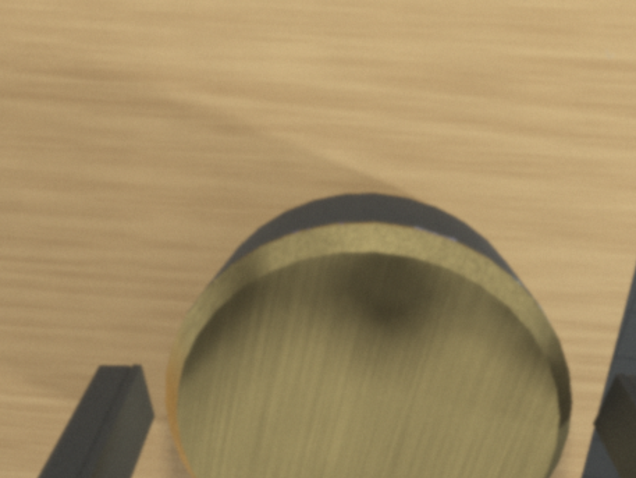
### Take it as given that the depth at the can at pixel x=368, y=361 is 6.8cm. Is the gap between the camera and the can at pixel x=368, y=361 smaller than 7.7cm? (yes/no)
yes

